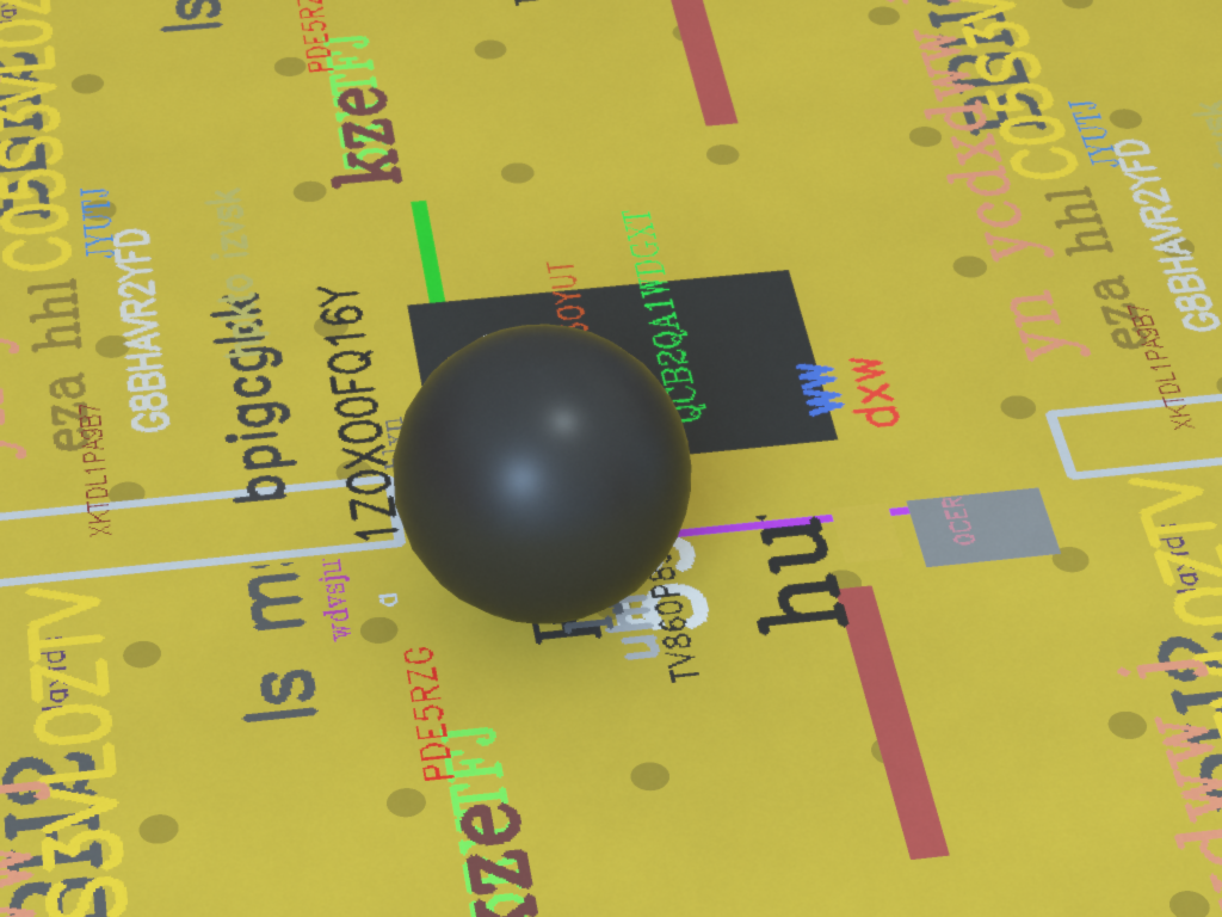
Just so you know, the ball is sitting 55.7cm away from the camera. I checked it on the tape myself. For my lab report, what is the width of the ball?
approx. 4.2cm
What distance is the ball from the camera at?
55.7cm
